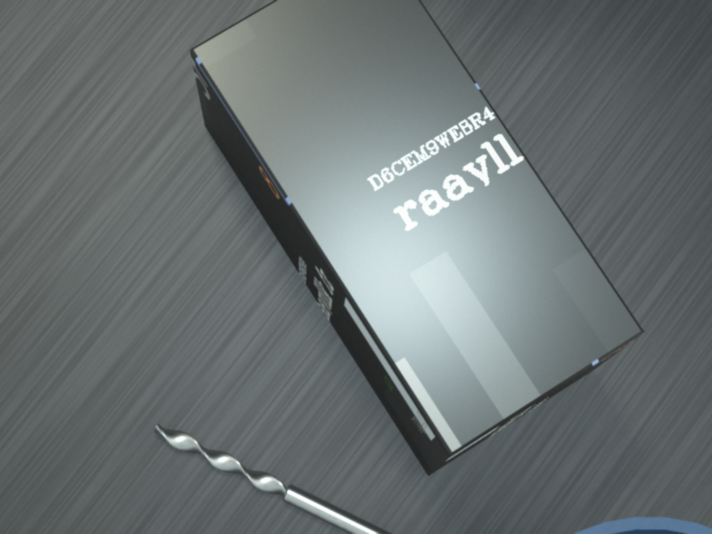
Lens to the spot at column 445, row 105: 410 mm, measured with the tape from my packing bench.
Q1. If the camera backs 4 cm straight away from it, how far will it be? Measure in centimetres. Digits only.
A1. 45

